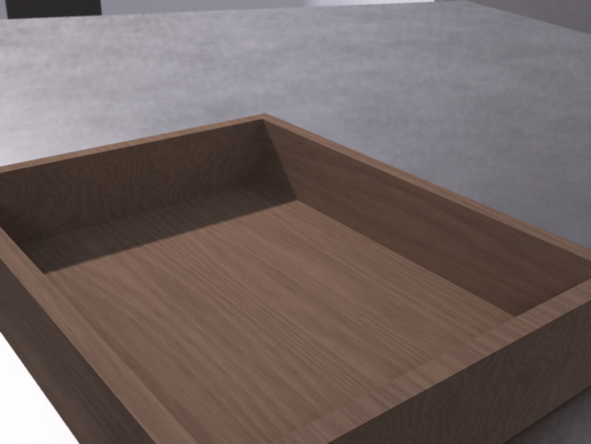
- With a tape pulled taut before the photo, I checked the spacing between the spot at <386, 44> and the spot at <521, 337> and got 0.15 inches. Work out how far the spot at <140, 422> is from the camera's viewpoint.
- 6 inches
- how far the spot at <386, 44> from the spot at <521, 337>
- About 21 inches, going by the photo. Is 0.15 inches a typo?
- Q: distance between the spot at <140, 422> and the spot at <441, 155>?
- 11.5 inches
